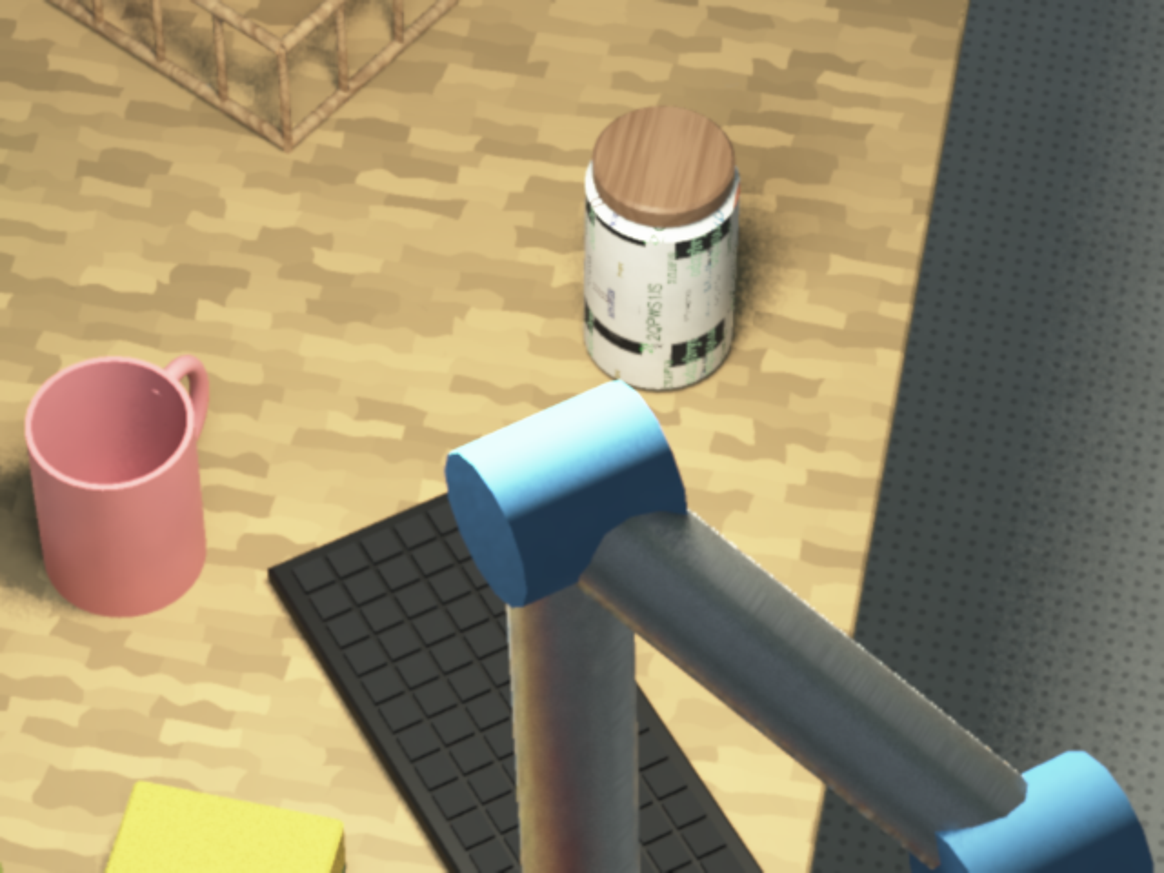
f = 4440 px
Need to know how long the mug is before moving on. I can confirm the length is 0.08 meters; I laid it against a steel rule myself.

0.08 meters

